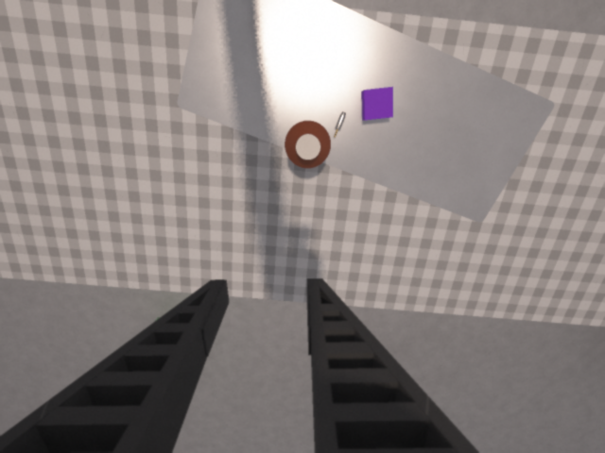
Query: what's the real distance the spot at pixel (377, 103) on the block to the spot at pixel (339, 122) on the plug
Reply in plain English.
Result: The distance is about 6.3 cm.
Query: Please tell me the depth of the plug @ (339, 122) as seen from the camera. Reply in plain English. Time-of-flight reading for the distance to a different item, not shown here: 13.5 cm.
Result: Roughly 45.9 cm from the viewpoint.
